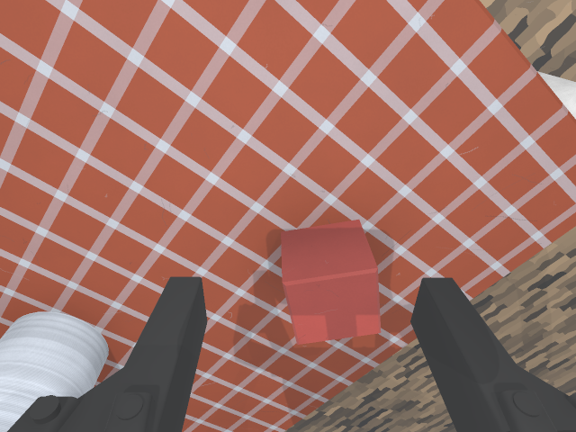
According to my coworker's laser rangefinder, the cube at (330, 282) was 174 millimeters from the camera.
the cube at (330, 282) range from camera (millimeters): 174
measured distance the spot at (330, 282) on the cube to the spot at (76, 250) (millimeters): 157
